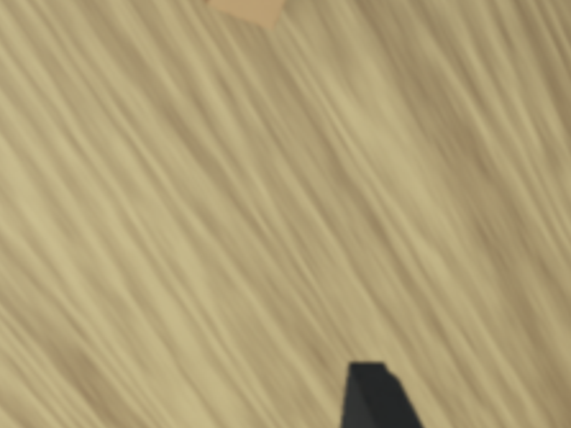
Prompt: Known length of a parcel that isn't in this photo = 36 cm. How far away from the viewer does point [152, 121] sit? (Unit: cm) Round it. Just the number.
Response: 41

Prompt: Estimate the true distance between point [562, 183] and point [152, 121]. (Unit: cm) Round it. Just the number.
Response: 21

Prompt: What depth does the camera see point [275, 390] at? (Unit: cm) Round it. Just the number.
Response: 48

